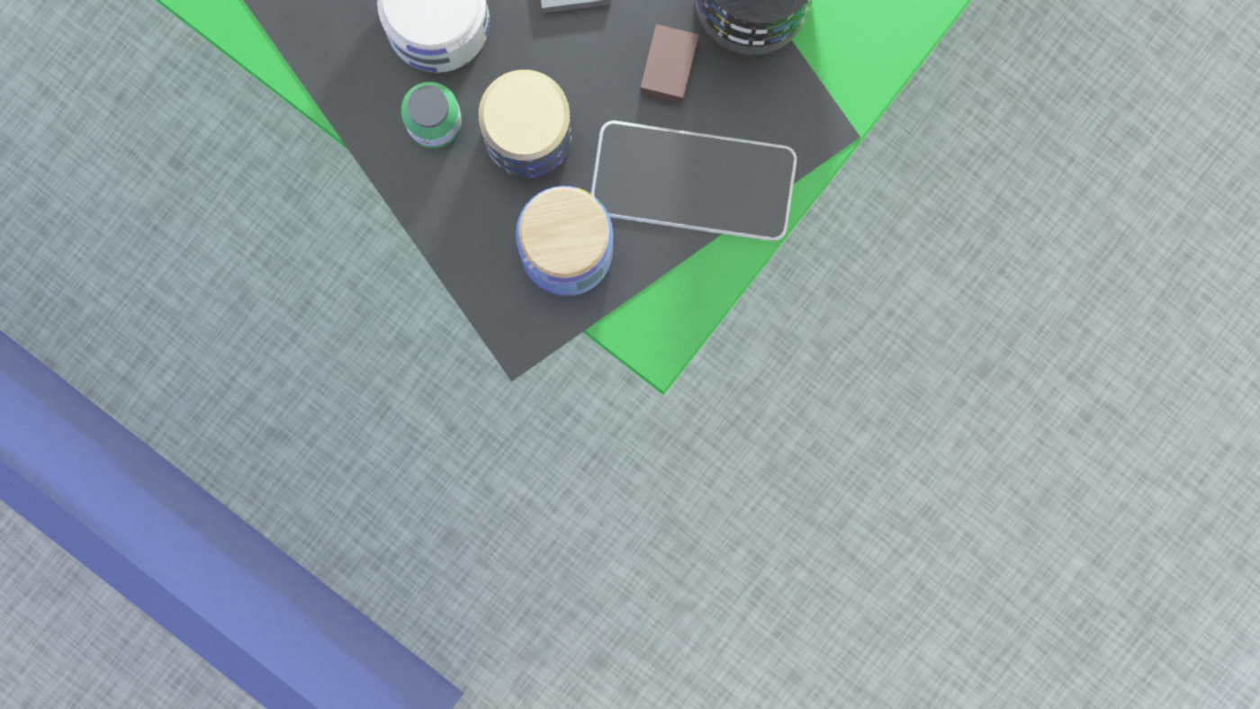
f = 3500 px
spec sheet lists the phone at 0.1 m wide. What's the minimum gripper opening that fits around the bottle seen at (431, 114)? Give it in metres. About 0.06 m
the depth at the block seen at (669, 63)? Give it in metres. About 3.63 m
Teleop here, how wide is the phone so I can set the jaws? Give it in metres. 0.1 m
